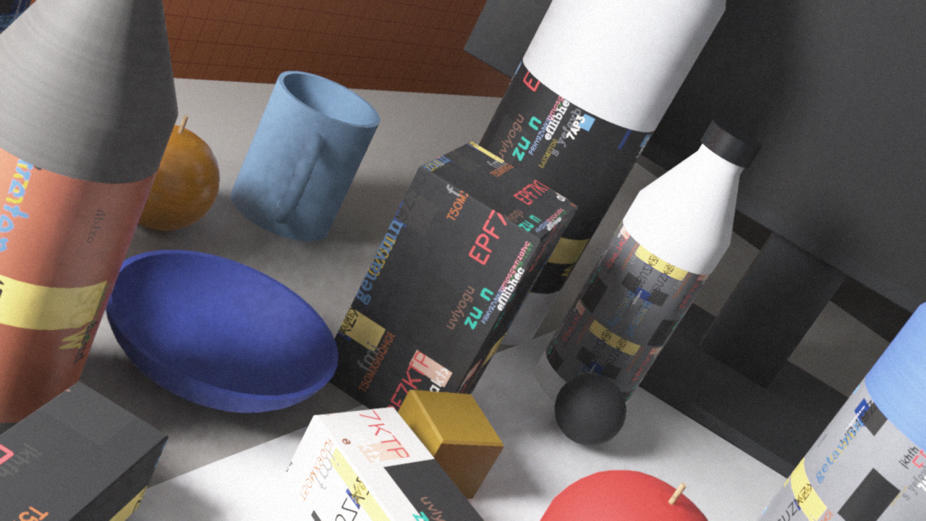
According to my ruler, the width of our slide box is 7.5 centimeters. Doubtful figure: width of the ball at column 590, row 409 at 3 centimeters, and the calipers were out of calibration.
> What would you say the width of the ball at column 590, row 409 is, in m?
I'd estimate 0.039 m.
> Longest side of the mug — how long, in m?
I make the mug about 0.105 m.
